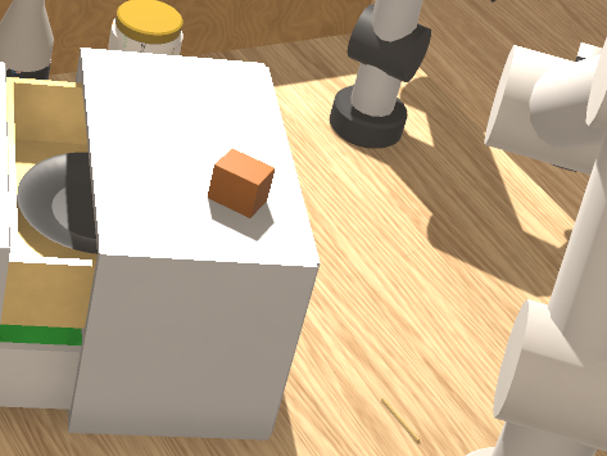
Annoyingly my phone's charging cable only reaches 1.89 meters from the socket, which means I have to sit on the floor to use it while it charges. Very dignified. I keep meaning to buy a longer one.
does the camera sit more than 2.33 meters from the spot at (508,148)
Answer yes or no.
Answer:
no
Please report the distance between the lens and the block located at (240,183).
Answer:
The block located at (240,183) sits about 1.3 meters away.
